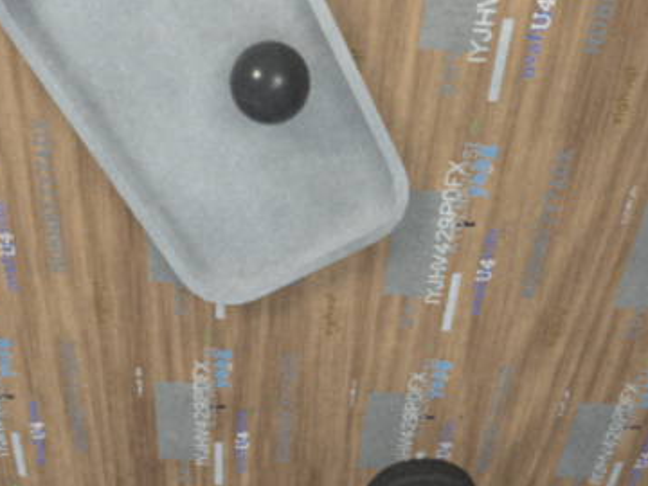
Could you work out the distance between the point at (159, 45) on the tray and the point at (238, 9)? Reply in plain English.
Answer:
roughly 4.7 centimetres
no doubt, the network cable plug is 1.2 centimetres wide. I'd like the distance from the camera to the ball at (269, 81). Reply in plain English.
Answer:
About 31.5 centimetres from the camera.
